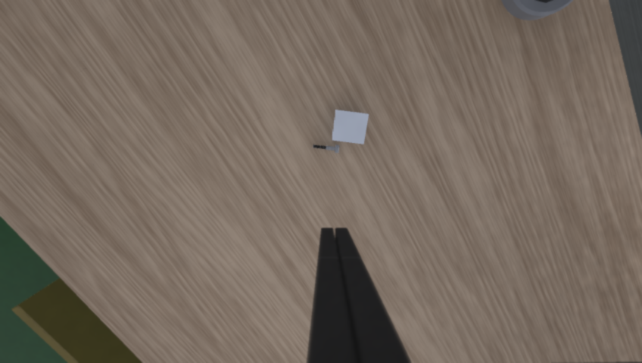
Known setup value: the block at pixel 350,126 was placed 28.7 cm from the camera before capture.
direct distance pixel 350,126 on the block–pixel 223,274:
27.8 cm.
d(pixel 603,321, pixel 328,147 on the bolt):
48.2 cm.
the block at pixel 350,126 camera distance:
28.7 cm.
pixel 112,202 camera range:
35.3 cm.
